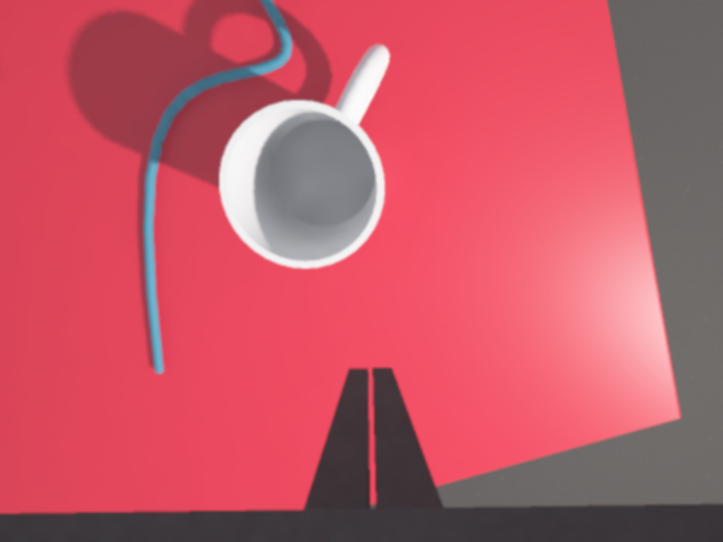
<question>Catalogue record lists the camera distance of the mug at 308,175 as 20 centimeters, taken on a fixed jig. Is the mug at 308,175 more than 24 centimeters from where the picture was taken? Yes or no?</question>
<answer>no</answer>
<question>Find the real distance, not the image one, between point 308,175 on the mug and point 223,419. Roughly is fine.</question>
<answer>15 centimeters</answer>
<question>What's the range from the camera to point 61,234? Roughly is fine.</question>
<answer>21 centimeters</answer>
